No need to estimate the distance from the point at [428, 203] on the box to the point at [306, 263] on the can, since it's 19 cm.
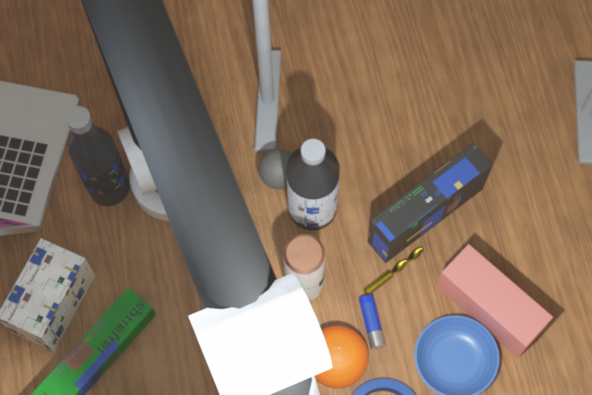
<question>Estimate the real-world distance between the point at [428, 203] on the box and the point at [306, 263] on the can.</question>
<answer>19 cm</answer>
